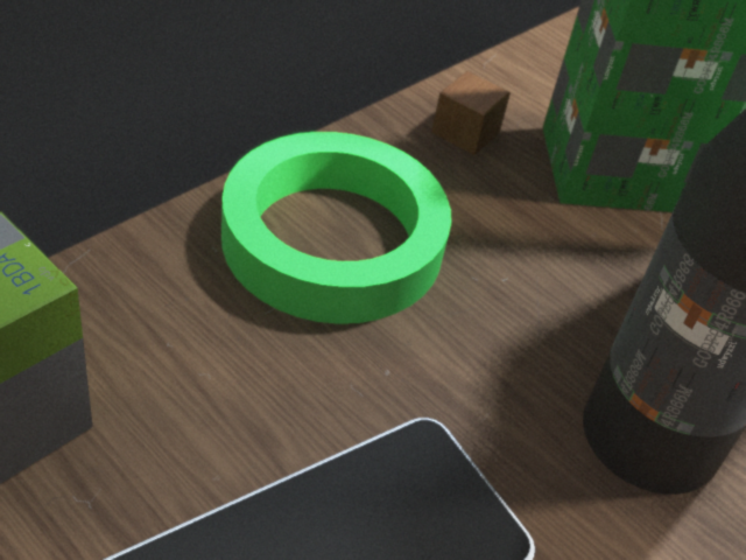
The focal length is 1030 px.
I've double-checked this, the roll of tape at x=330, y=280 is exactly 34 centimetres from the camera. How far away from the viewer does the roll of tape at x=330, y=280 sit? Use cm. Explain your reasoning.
Distance: about 34.0 cm (as stated)
There's nothing to calculate: the depth is 34.0 cm.
